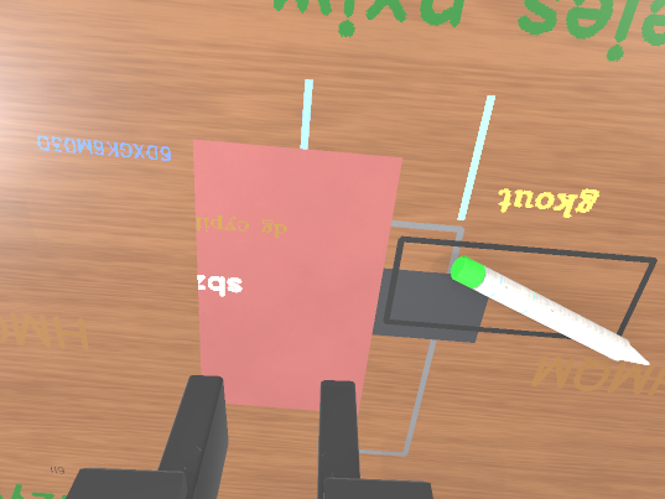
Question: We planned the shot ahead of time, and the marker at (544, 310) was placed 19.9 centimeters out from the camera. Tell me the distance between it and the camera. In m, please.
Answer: 0.199 metres

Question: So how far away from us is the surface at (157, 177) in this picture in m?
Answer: about 0.182 metres

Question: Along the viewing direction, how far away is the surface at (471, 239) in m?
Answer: about 0.194 metres

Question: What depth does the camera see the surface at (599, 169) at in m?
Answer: about 0.181 metres

